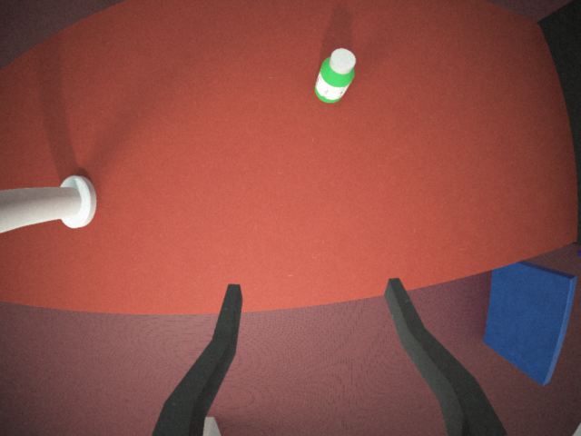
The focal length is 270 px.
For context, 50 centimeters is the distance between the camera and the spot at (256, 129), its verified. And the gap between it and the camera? Depth: 50 centimeters.
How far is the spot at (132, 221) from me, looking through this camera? 50.2 centimeters from the camera.
